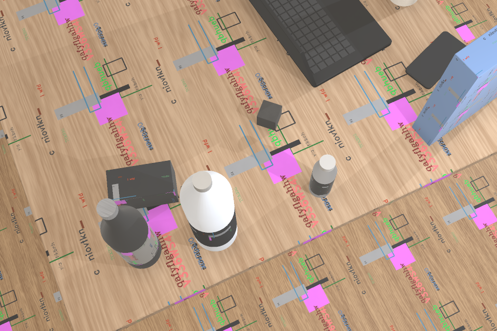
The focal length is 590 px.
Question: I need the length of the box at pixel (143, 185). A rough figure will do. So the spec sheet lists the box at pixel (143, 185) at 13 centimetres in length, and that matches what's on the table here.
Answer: No need to estimate: it's 13 centimetres.

